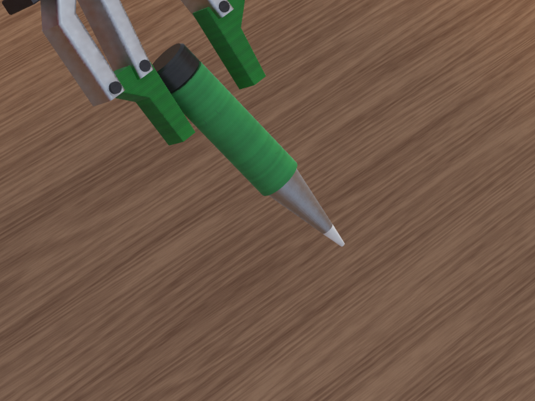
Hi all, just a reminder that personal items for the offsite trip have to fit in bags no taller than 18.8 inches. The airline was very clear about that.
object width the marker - 0.7 inches.
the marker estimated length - 4.2 inches.
